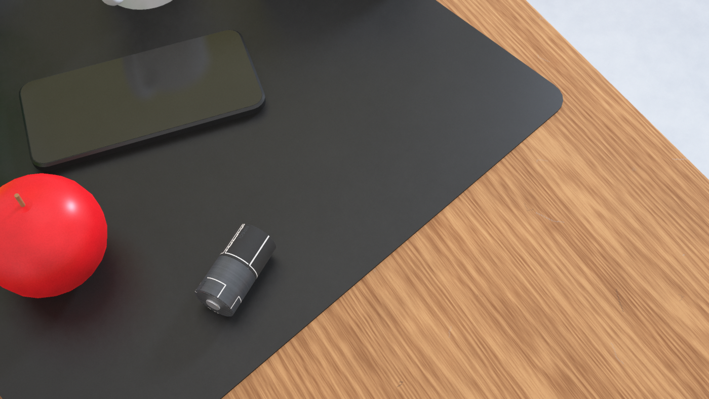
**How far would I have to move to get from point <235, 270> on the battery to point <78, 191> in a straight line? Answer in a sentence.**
That's roughly 100 millimeters.

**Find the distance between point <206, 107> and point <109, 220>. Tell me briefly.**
approx 102 millimeters

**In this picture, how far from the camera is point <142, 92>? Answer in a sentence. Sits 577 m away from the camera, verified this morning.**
It looks closer to 577 millimeters, so I'd double-check that 577 m.

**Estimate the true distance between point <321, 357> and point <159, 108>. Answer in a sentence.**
I get 210 millimeters.

